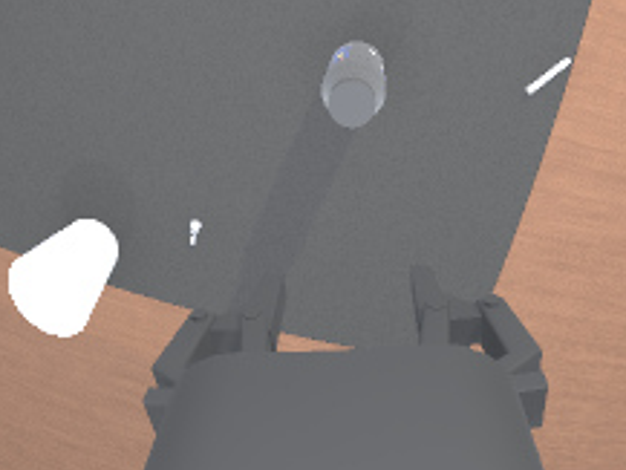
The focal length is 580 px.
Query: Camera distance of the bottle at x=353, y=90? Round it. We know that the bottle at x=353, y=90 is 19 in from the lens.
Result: 19 in, going by the figure you gave.
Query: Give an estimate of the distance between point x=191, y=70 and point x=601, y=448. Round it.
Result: Straight line: 105 in.
